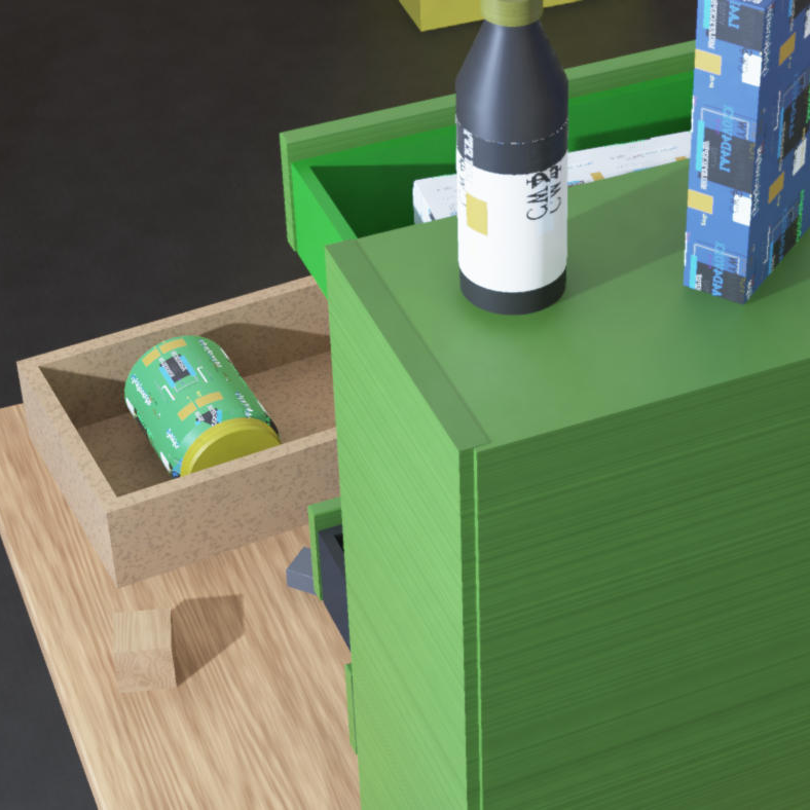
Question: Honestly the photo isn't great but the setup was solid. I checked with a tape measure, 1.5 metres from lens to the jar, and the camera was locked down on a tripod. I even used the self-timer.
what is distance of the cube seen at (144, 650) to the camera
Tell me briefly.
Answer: 1.39 metres from the camera.

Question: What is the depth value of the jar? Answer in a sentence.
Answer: It's 1.5 metres.

